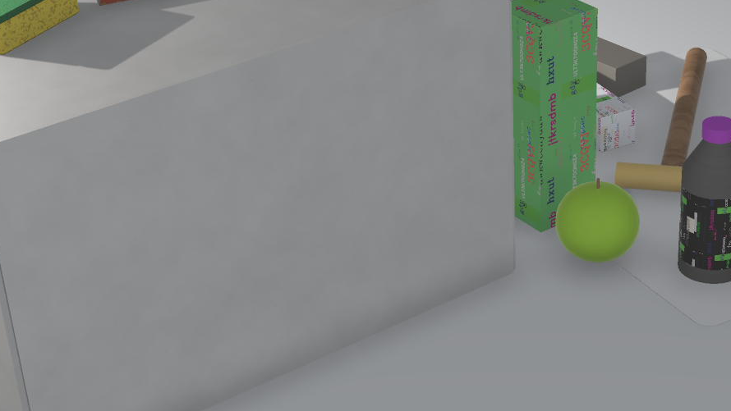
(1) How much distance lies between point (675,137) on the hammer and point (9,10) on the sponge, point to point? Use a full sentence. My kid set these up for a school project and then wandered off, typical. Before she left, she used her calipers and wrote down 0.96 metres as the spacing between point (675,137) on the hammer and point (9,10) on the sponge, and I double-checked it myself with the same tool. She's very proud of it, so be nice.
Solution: Measured point to point, point (675,137) on the hammer and point (9,10) on the sponge are 0.96 metres apart.
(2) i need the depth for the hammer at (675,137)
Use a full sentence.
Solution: The hammer at (675,137) has a depth from the camera of 2.2 metres.
